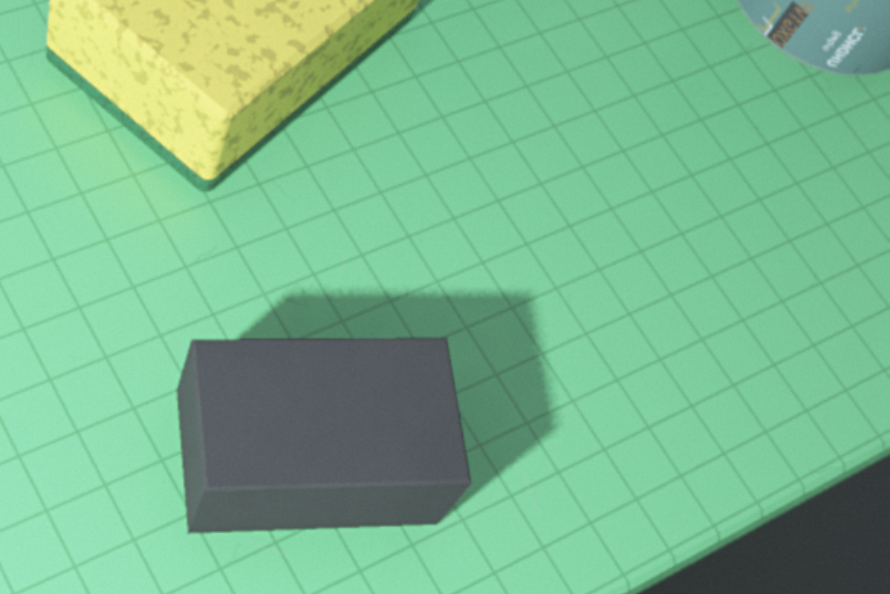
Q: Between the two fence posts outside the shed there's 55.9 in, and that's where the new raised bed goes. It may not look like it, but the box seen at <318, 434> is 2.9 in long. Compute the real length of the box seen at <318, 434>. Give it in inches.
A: 2.9 in
